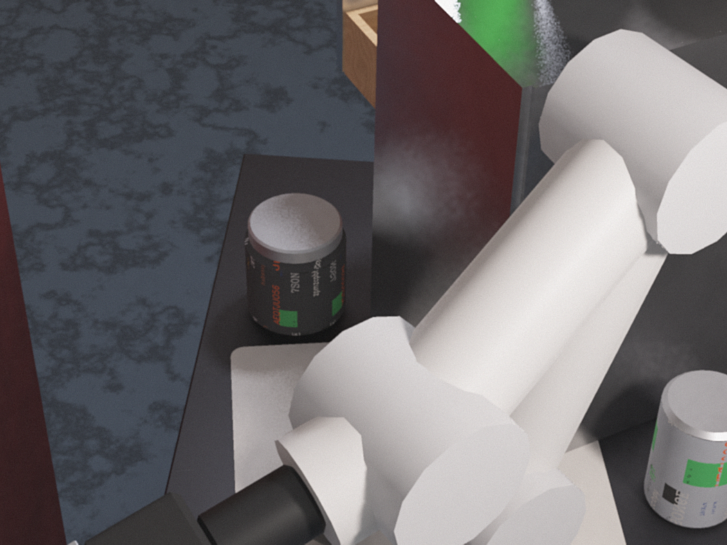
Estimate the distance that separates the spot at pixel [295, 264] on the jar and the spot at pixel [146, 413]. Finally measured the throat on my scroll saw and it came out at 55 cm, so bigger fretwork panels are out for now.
98.4 cm

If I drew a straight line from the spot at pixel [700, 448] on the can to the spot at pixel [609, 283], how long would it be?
28.3 cm

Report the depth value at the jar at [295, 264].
133 cm

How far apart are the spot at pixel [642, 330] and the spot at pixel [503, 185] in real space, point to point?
22.7 cm

